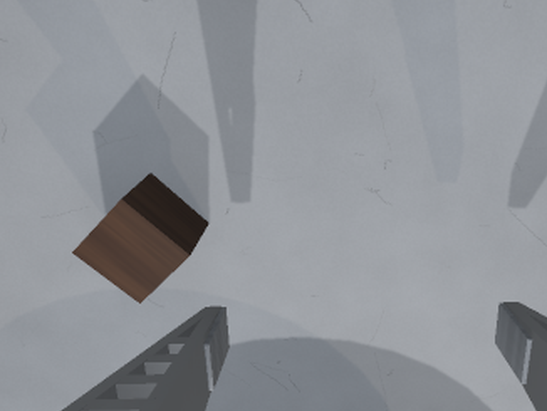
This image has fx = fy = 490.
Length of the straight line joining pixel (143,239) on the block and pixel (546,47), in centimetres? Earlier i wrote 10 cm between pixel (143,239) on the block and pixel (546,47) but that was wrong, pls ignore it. about 13 cm
